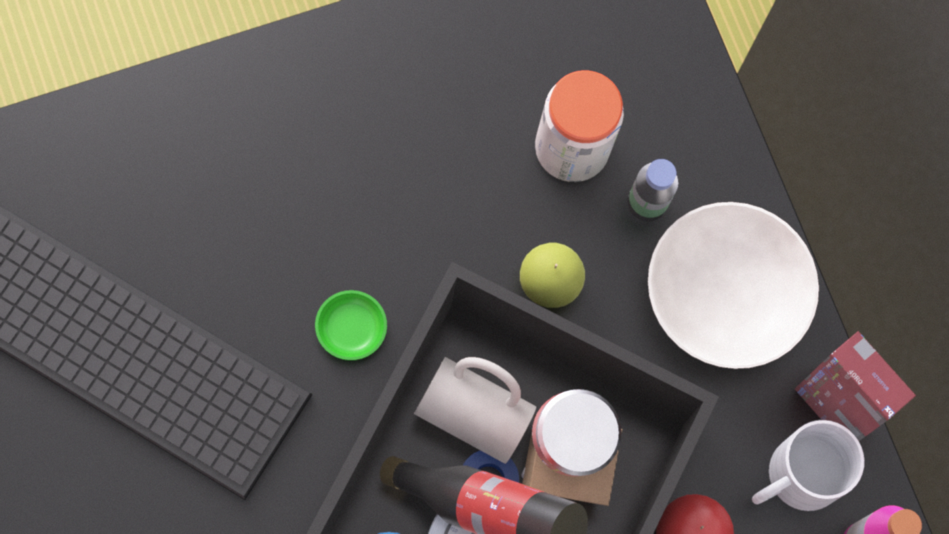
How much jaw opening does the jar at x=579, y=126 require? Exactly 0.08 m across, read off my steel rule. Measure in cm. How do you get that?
Physical size ≈ 8.0 cm (as stated)
So the width is 8.0 cm.
